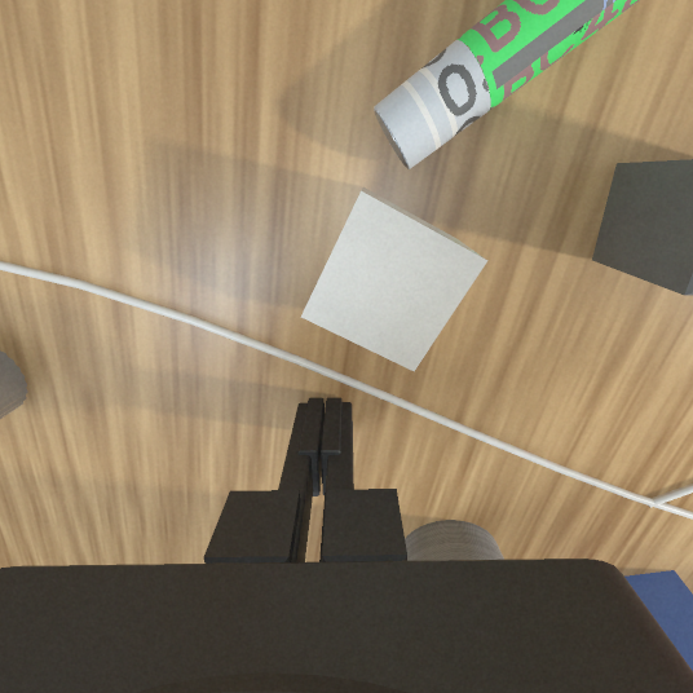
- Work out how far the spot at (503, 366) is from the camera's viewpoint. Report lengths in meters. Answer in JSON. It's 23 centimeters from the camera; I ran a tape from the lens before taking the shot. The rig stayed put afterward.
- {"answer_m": 0.23}
